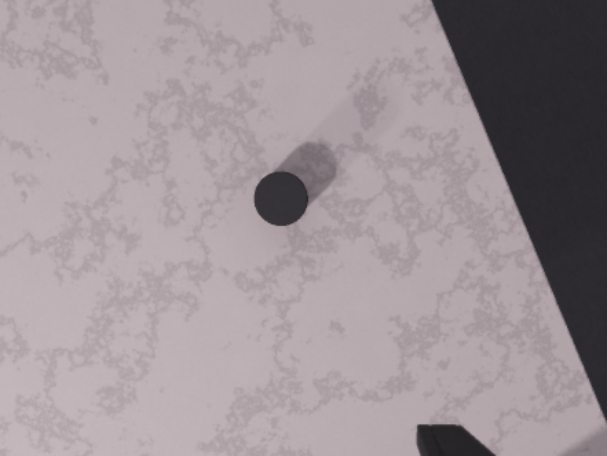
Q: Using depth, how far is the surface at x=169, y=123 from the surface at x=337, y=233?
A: 0.16 m
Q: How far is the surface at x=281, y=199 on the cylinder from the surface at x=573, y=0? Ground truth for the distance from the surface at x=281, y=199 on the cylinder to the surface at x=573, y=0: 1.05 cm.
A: Roughly 1.05 m. The 1.05 cm figure must have the wrong number or unit.
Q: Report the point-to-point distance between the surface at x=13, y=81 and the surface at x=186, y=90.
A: 0.14 m
